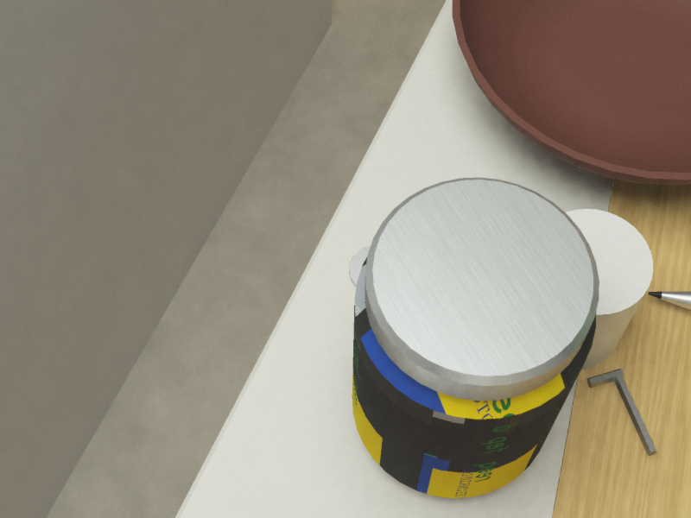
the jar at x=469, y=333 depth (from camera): 11.7 inches
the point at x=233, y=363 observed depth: 54 inches
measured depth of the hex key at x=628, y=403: 15.5 inches
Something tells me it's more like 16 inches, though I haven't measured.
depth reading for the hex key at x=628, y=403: 15.5 inches
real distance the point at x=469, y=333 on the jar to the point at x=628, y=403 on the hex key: 4.8 inches
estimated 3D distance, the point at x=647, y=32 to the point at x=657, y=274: 4.5 inches
